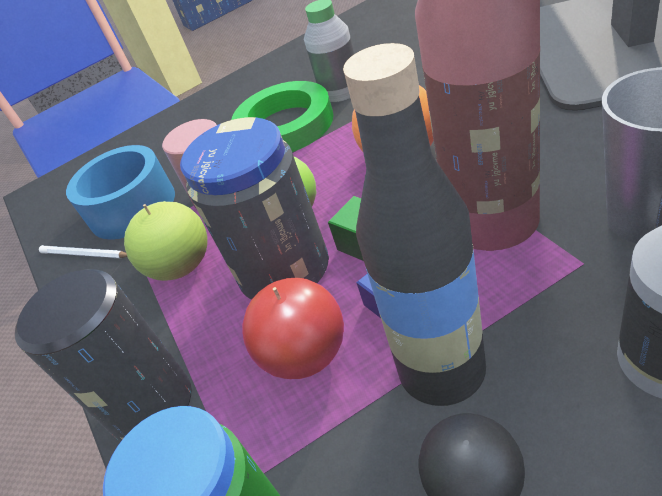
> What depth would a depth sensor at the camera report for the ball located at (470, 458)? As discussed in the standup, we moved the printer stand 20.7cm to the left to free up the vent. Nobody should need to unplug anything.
The camera is 29.4cm from the ball located at (470, 458).
